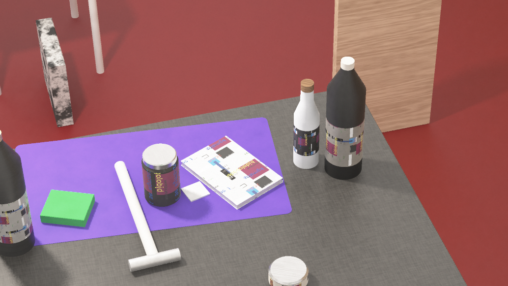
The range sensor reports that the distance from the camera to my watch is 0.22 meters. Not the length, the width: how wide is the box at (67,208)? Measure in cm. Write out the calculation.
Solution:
Depth ≈ 286.1 cm
Edges: (44, 205), (90, 210)
Apparent size = √((90 − 44)² + (210 − 205)²) = 46 px
Focal length ≈ 1280 px
True size = depth × apparent size / focal length = 286.1 × 46 / 1280 = 10.3 cm
